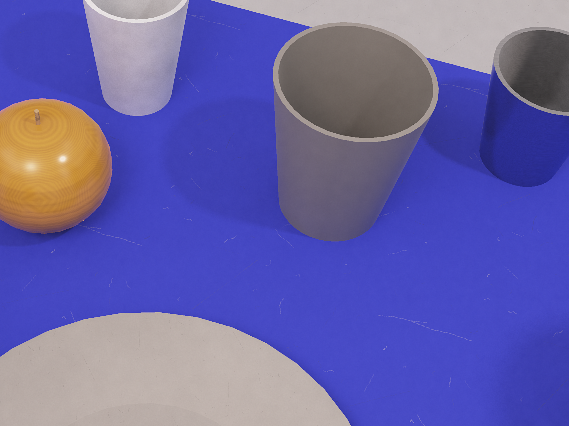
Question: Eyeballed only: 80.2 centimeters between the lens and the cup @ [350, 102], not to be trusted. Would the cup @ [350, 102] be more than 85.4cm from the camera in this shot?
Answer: No.

